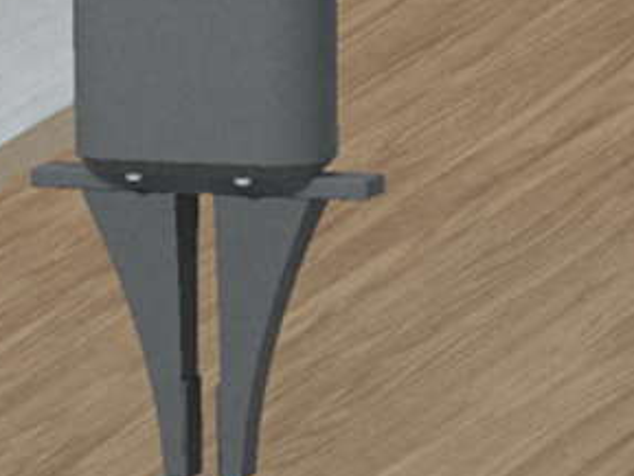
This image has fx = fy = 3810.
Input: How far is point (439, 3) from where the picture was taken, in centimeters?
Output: It's roughly 290.6 centimetres from the lens.
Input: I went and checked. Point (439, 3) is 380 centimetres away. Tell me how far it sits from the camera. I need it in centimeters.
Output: The camera is 380 centimetres from point (439, 3).
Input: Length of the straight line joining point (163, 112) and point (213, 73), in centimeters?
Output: 2.6 centimetres
